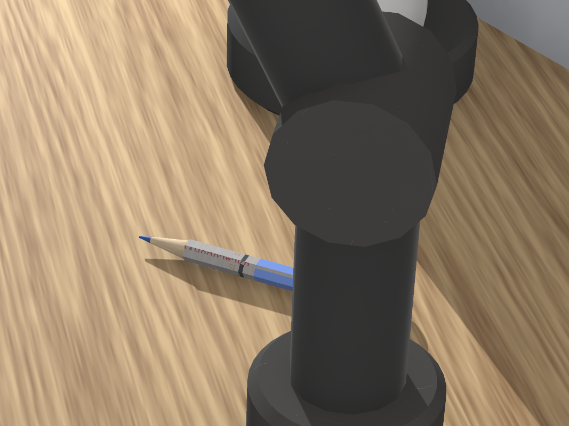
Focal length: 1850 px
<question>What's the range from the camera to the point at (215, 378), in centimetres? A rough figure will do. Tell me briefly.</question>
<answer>The depth is 78 centimeters.</answer>
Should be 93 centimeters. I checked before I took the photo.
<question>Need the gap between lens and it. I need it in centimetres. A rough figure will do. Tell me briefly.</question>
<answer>It's 93 centimeters away.</answer>
